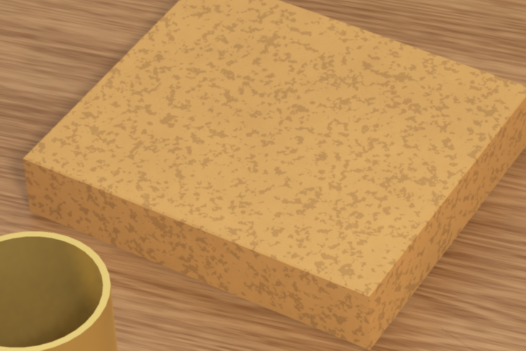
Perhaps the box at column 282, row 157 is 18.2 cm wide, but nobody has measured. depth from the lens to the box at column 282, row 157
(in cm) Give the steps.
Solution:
Actual size ≈ 18.7 cm
Edge pixels: (103, 77), (465, 225)
Size in pixels = √((465 - 103)² + (225 - 77)²) = 391 px
Focal length ≈ 2390 px
Distance = focal length × actual size / size in pixels = 2390 × 18.7 / 391 = 114.3 cm
